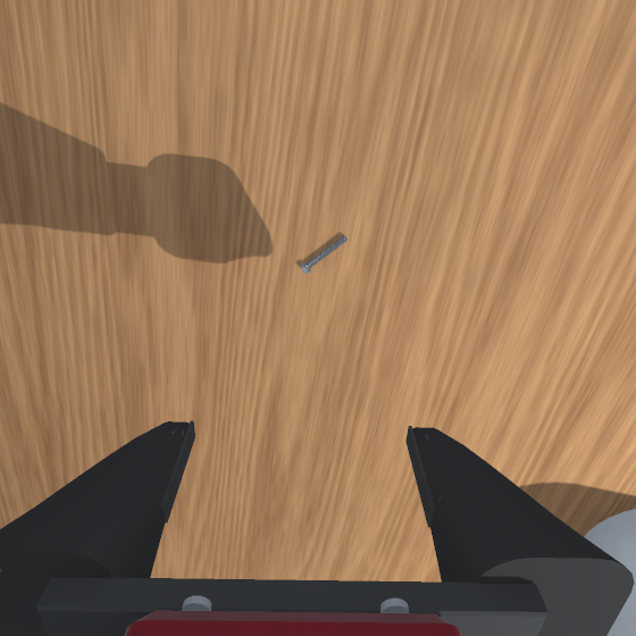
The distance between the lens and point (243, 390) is 26cm.
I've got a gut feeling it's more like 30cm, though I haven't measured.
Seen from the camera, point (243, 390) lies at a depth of 26cm.
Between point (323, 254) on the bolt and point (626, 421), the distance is 17cm.
